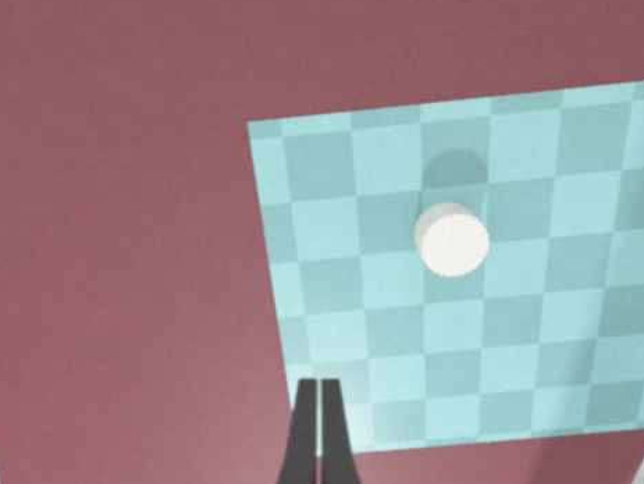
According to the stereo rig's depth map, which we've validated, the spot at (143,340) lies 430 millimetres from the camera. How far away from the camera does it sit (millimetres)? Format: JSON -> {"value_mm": 430}
